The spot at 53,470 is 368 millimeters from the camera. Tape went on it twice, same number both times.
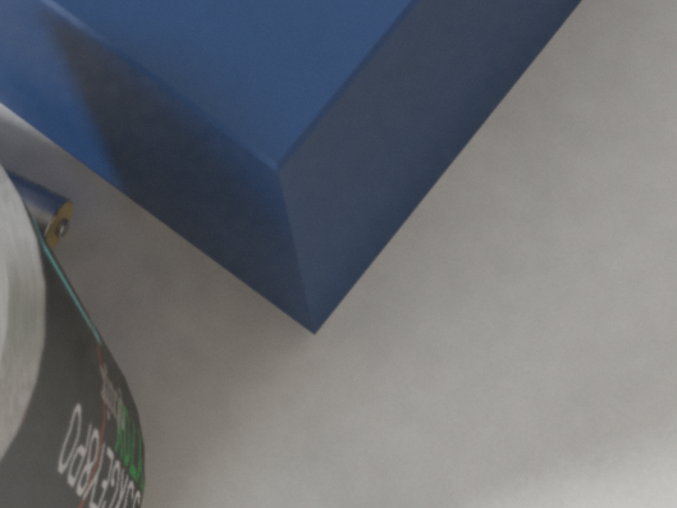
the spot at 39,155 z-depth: 480 millimeters
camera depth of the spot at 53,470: 368 millimeters
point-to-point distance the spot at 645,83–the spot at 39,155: 127 millimeters
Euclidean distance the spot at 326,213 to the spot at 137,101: 41 millimeters
